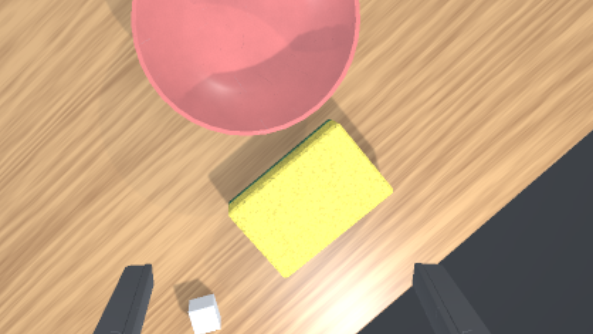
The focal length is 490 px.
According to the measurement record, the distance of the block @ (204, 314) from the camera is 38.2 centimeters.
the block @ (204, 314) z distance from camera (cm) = 38.2
